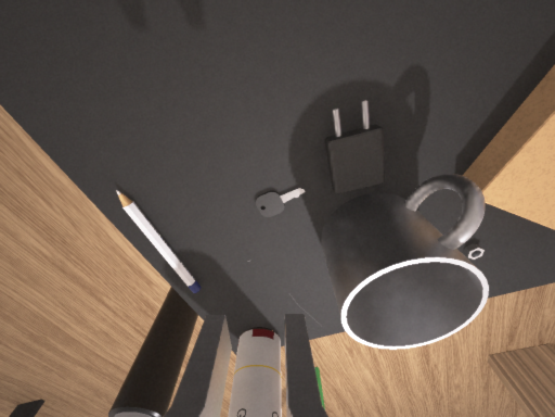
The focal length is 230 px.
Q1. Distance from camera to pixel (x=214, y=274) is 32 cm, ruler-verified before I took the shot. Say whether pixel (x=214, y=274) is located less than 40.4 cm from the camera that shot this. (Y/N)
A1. Y

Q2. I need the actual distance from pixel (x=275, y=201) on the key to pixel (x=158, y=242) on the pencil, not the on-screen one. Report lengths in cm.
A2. 15.2 cm

